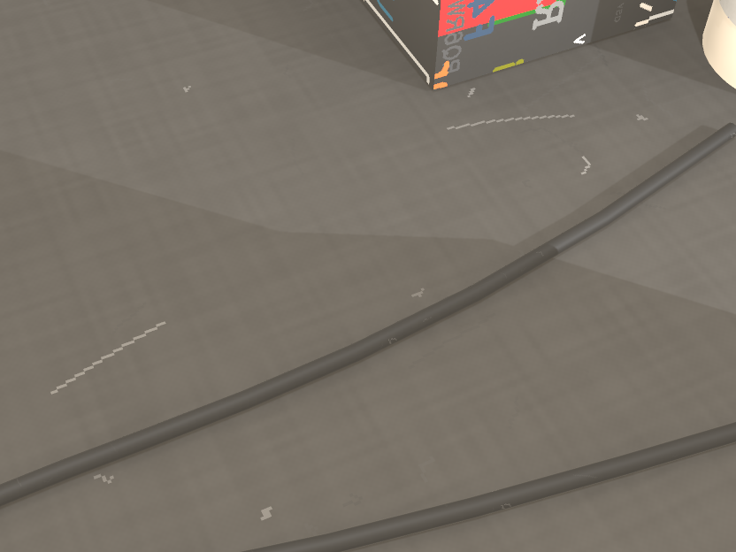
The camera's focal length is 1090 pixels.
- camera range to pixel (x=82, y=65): 26.4 centimeters.
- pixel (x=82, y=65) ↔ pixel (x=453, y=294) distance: 11.2 centimeters.
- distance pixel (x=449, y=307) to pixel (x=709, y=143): 7.9 centimeters.
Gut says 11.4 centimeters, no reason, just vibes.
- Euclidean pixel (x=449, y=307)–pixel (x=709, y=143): 7.9 centimeters.
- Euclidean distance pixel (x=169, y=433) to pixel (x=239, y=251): 4.7 centimeters.
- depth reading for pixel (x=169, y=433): 19.4 centimeters.
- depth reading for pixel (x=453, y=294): 21.7 centimeters.
